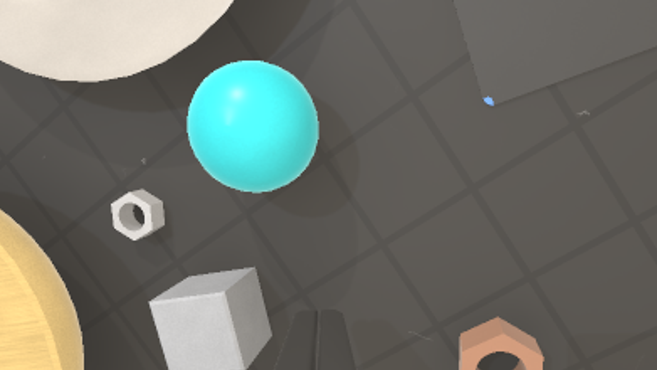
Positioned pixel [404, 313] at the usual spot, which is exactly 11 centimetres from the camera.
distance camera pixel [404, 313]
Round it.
11 centimetres.
